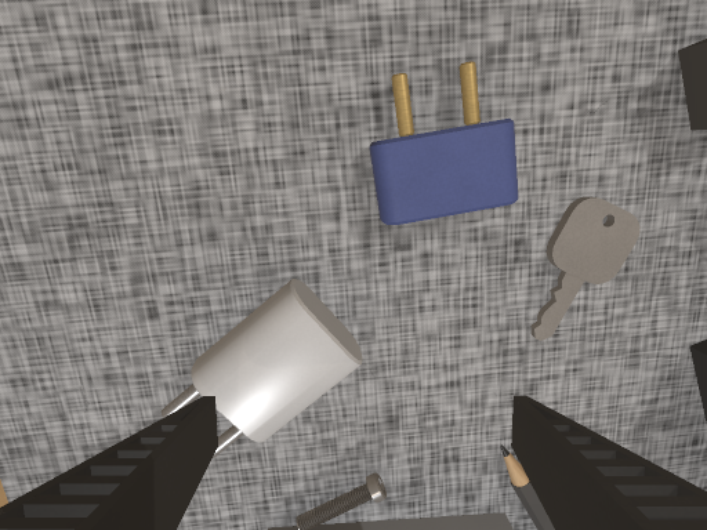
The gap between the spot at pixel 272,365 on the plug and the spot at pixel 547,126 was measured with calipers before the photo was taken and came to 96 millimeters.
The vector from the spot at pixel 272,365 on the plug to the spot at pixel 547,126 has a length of 96 millimeters.
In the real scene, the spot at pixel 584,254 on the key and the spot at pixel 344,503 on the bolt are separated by 105 millimeters, point to point.
